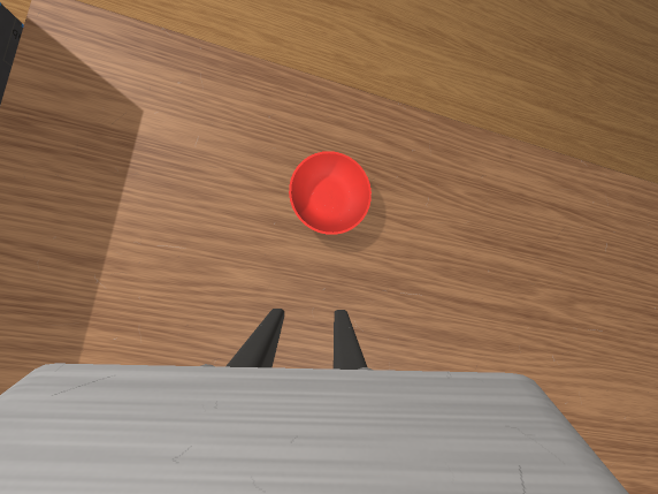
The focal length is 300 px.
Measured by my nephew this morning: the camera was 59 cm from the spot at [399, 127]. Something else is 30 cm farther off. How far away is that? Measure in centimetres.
That comes to 89 cm.
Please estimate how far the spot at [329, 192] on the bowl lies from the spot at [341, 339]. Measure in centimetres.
45 cm
